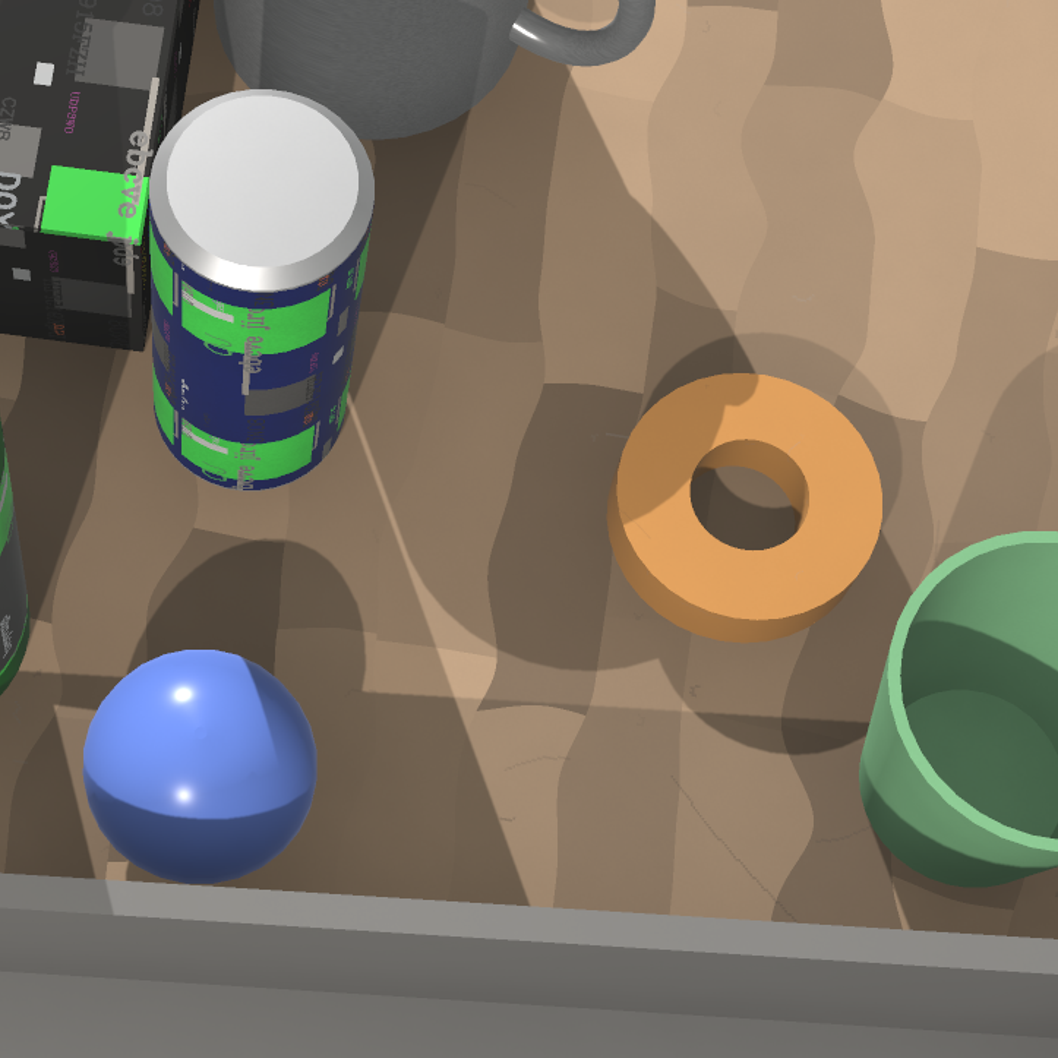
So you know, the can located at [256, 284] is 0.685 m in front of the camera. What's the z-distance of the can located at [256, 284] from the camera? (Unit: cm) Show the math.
Distance from the camera ≈ 68.5 cm (given)
No estimate is needed, so the answer is 68.5 cm.
